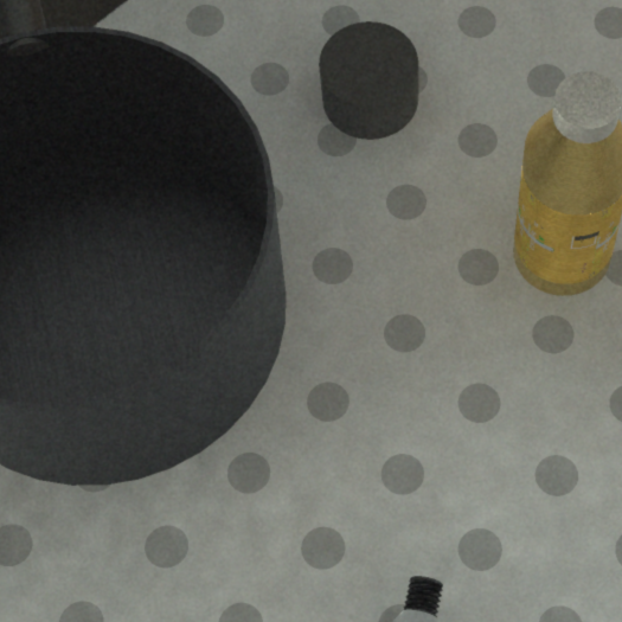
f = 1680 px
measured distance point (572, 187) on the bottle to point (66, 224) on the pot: 28.5 cm
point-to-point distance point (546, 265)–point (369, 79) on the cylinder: 14.3 cm
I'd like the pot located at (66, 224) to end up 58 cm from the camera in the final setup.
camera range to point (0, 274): 89.8 cm
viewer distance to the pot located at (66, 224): 90.8 cm
